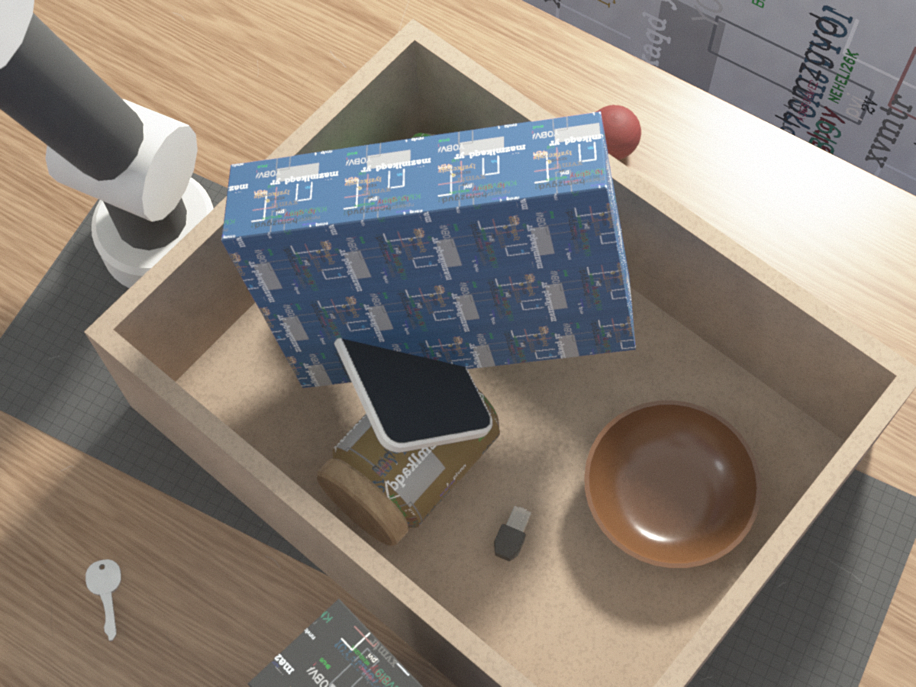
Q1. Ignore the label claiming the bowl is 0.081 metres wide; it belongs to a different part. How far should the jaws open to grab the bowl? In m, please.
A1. 0.112 metres.

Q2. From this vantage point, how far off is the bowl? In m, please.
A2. 0.907 metres.

